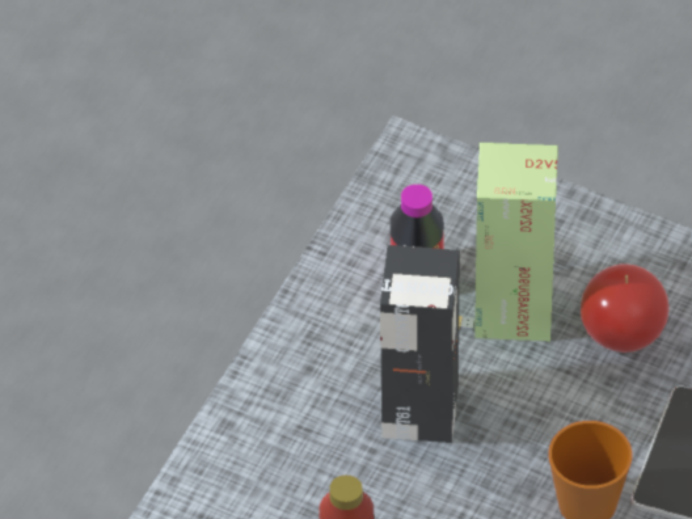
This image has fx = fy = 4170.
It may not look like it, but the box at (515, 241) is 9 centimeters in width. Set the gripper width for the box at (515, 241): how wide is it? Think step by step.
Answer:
True size = 9.0 cm (your figure)
No estimate is needed, so the answer is 9.0 cm.
